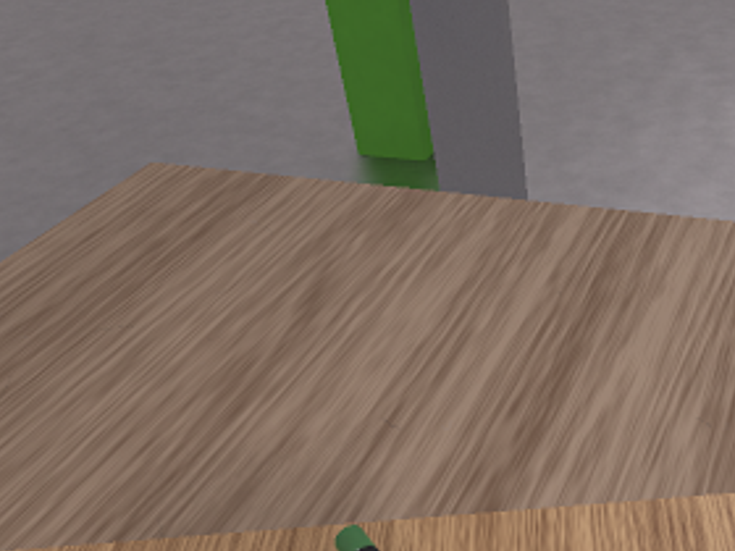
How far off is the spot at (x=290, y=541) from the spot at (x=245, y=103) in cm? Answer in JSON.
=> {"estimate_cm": 260.4}
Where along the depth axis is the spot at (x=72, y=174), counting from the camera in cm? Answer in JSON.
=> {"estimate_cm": 260}
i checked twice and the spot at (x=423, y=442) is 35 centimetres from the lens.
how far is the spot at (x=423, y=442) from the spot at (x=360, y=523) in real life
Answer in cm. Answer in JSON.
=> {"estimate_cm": 4.3}
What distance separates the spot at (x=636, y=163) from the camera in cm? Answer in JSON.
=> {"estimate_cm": 205.2}
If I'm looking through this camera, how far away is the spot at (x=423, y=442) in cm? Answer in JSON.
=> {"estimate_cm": 35}
